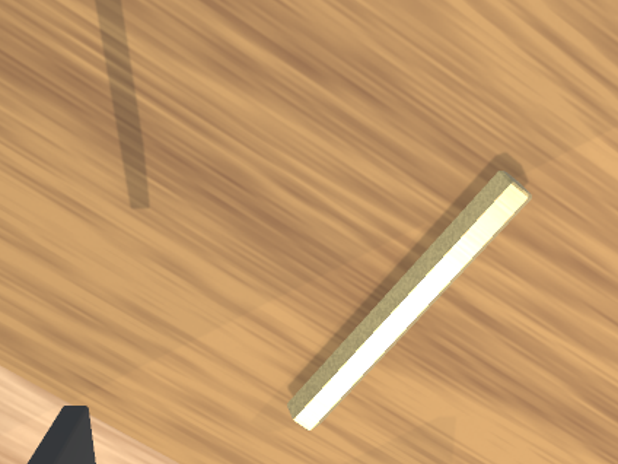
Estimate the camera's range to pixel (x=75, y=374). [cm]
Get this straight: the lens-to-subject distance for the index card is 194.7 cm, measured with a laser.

Depth: 15.5 cm.

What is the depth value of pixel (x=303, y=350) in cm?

It's roughly 15.1 cm from the lens.

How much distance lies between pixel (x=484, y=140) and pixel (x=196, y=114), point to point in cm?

The distance is about 5.3 cm.

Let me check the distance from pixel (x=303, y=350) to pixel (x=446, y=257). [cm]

The distance is about 3.7 cm.

